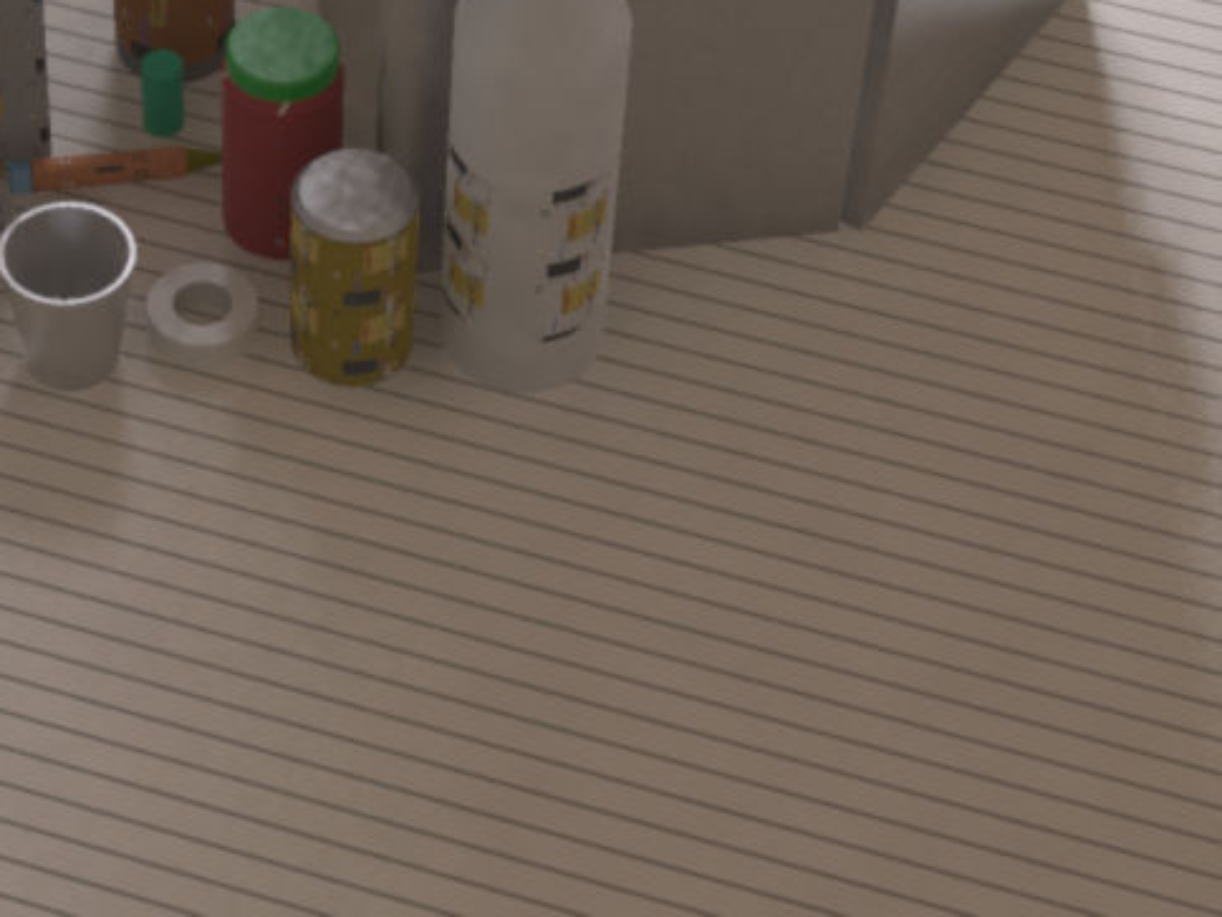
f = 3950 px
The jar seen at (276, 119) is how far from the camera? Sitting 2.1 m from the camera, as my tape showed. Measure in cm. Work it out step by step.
Depth = 210.0 cm (from the question)
So the depth is 210.0 cm.
